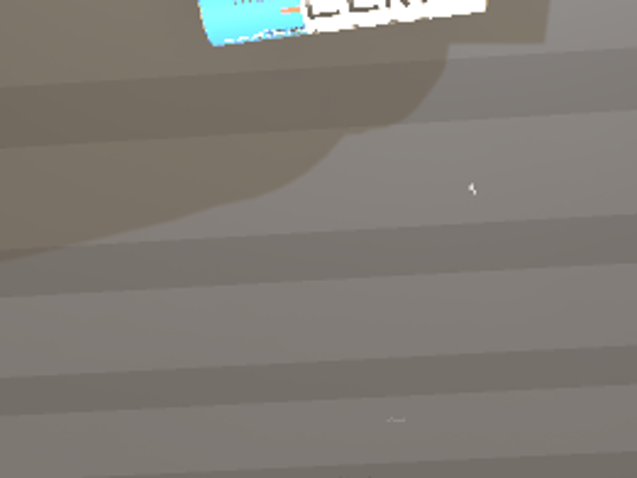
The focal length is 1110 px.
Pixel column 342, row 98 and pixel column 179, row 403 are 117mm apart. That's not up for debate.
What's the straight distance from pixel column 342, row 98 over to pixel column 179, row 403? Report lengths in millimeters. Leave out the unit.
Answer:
117
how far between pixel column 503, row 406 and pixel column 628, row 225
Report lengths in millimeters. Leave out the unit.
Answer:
74
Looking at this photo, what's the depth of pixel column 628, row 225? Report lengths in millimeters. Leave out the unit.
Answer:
285
